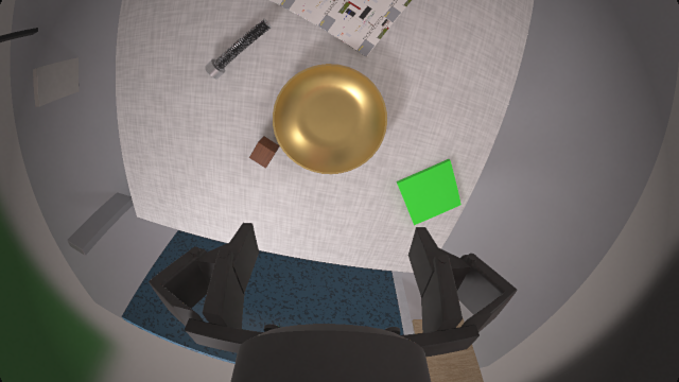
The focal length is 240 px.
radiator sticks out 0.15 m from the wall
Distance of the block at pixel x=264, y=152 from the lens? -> ~0.356 m
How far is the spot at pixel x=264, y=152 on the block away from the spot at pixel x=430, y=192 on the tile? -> ~0.295 m
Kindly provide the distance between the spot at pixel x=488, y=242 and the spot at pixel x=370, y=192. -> ~1.764 m
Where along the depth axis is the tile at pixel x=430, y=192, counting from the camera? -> ~0.42 m
